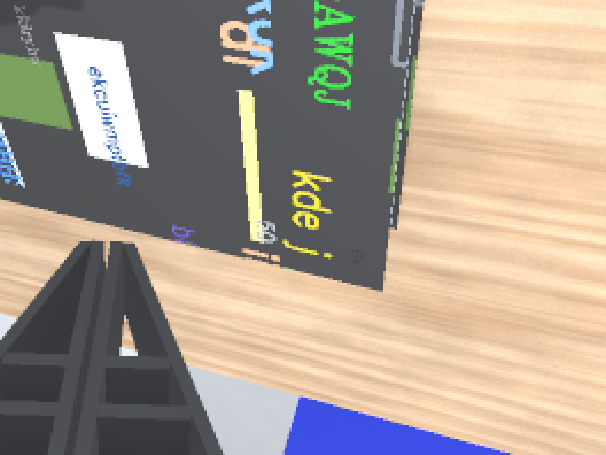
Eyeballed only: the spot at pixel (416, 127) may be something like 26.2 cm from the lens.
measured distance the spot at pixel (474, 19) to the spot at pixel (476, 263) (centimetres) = 9.1
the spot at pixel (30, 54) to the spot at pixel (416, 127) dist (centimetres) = 10.8
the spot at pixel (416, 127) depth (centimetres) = 20.9
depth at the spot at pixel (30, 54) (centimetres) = 19
